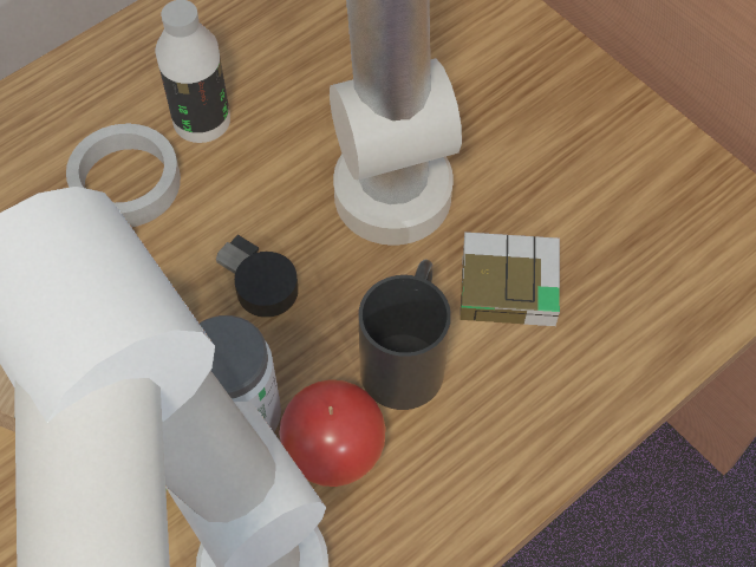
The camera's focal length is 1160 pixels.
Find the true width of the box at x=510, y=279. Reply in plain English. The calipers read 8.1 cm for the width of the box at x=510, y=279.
From what you told me, 8.1 cm.

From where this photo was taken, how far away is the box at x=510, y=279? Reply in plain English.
The depth is 97.1 cm.

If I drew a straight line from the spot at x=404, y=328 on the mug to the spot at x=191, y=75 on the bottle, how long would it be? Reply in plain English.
It comes to 28.4 cm.

